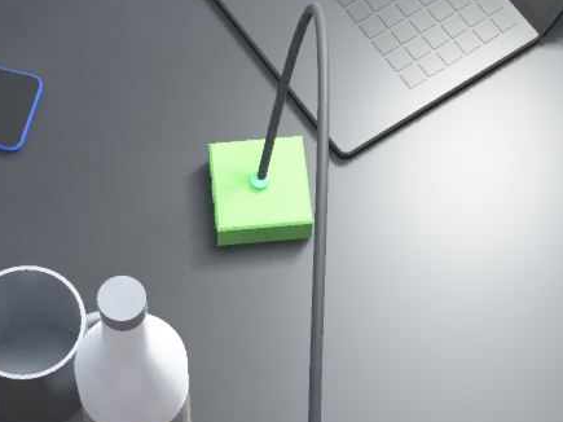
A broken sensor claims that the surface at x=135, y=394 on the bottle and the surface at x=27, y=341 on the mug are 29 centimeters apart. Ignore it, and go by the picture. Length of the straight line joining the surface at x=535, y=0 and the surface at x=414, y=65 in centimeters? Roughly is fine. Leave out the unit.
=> 11
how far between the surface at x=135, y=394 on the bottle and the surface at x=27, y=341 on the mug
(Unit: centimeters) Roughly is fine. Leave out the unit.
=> 25
